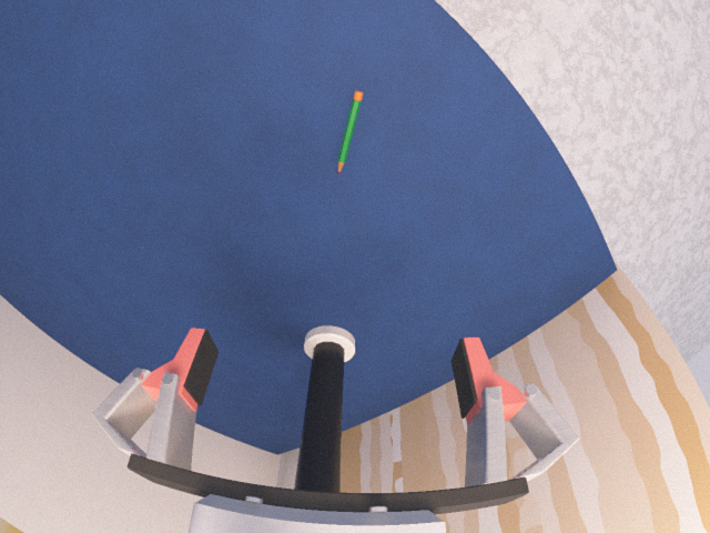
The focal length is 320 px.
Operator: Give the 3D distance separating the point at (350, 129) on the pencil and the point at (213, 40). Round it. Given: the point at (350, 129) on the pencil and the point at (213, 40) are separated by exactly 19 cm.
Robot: 19 cm
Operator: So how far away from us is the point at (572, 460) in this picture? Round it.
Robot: 36 cm
